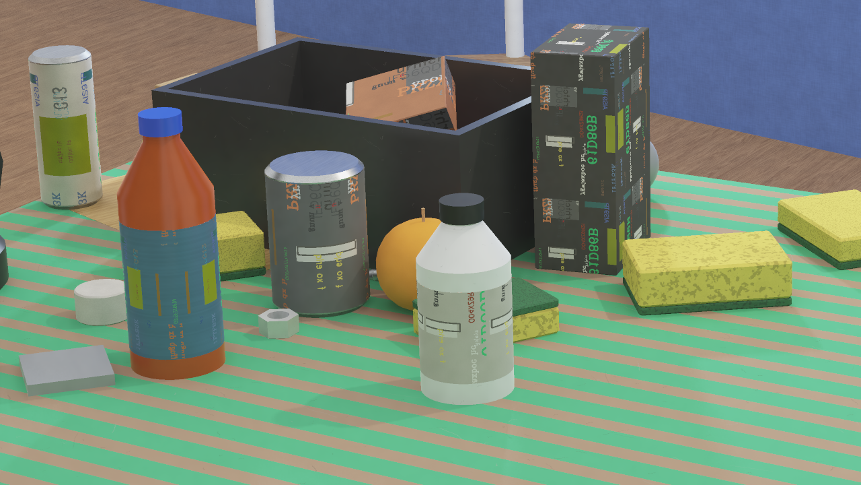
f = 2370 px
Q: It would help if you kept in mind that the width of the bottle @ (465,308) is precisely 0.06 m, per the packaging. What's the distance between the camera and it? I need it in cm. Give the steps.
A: Actual size = 6.0 cm (from the question)
Edges: (417, 300), (511, 297)
Size in pixels = sqrt((511 - 417)^2 + (300 - 297)^2) = 94 px
Distance from the camera = focal length * actual size / size in pixels = 2370 * 6.0 / 94 = 151.3 cm
